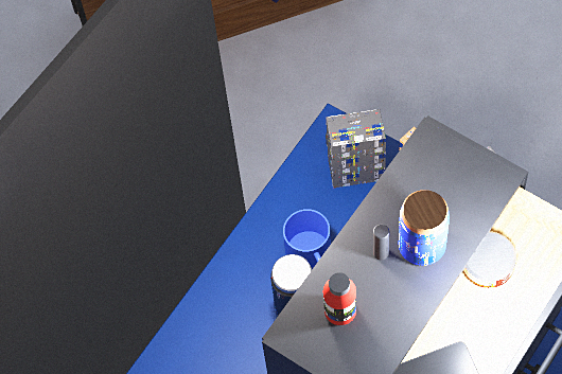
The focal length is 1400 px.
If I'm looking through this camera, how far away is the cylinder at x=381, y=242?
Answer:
Depth: 205 cm.
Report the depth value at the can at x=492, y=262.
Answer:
It's roughly 218 cm from the lens.
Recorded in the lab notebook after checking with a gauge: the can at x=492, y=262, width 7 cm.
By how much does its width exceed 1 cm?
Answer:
It works out to 6 cm.
